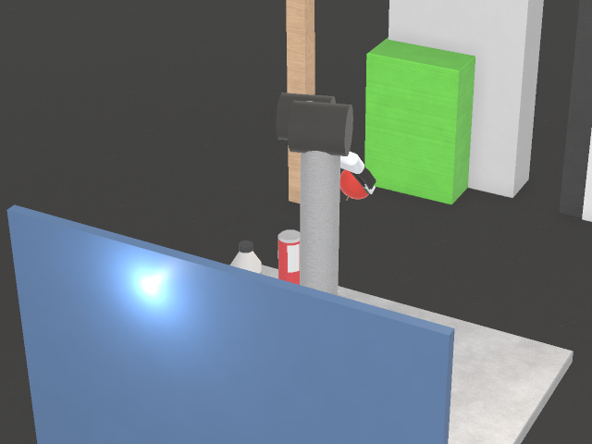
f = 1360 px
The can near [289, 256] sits 2.88 m from the camera.
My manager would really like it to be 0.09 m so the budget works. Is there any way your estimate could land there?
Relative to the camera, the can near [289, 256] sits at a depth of 2.88 m.
